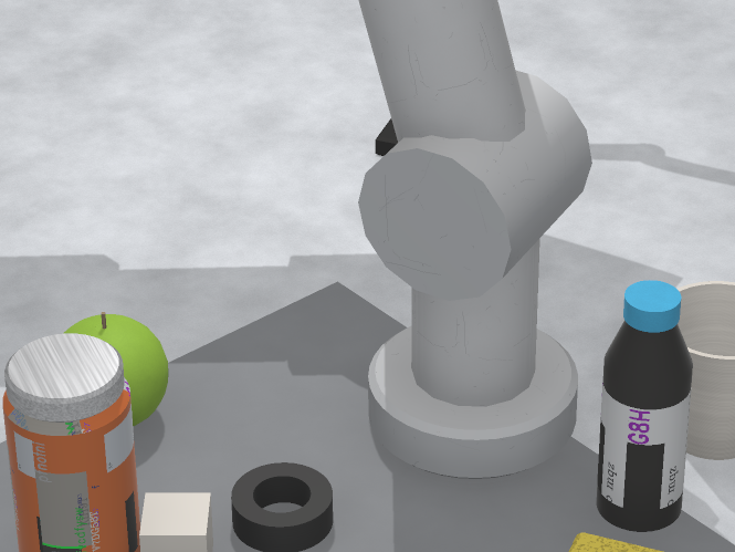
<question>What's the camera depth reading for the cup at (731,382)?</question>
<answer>Depth: 4.5 ft.</answer>
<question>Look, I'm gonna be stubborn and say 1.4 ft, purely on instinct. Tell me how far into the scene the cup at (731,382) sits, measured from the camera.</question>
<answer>It's roughly 4.5 ft from the lens.</answer>
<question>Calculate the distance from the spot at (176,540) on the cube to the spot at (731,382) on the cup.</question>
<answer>approx 1.1 ft</answer>
